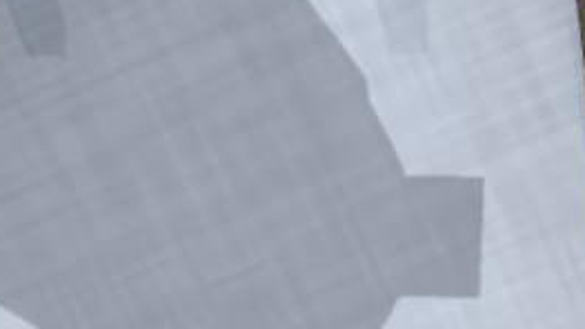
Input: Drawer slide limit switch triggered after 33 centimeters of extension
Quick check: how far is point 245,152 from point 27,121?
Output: 4.6 centimeters
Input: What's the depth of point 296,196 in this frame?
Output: 17.3 centimeters
